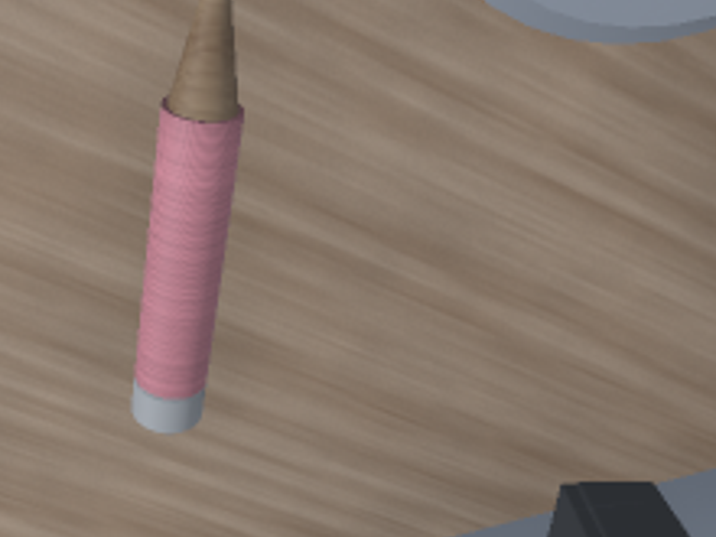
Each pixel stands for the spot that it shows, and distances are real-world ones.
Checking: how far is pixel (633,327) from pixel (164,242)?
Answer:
112 mm
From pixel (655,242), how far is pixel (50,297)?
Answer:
131 mm
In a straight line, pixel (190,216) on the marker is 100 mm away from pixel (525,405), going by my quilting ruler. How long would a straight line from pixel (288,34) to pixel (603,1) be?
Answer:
57 mm
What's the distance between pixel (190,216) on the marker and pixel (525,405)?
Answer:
100 mm
